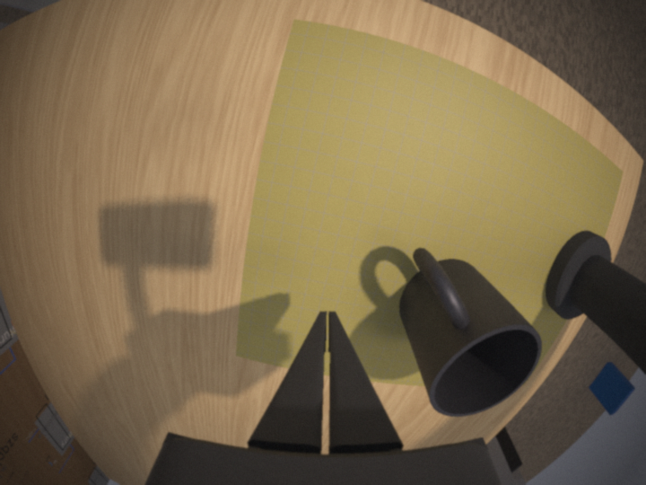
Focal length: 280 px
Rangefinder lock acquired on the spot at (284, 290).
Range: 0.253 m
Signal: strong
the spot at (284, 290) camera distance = 0.253 m.
